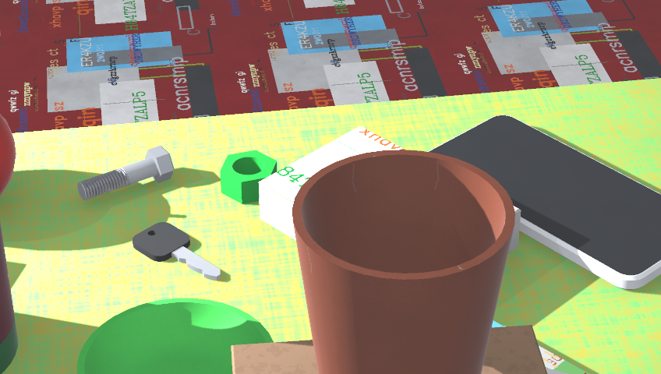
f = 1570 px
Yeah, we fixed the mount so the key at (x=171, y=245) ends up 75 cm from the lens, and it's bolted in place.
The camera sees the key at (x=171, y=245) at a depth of 75 cm.
